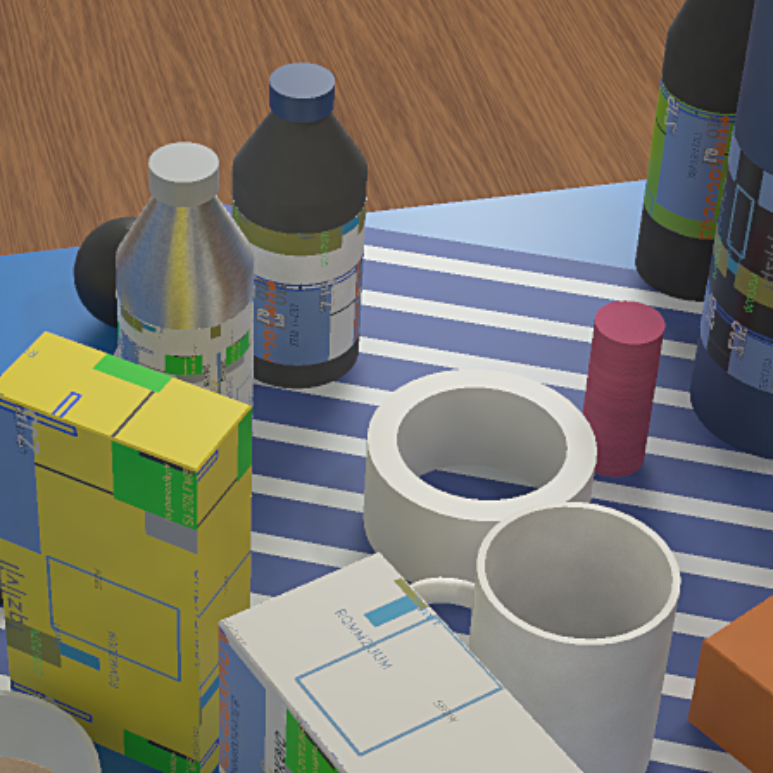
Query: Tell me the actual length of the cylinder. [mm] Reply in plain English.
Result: 86 mm, roughly.
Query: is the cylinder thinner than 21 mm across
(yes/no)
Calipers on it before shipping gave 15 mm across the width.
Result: yes
